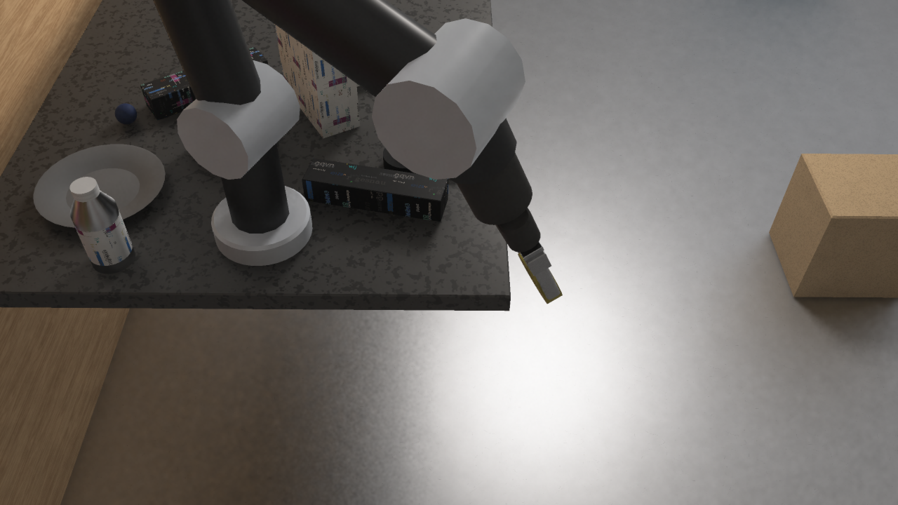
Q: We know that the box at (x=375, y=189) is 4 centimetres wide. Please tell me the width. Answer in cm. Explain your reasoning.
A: Actual size ≈ 4.0 cm (as stated)
Answer: 4.0 cm
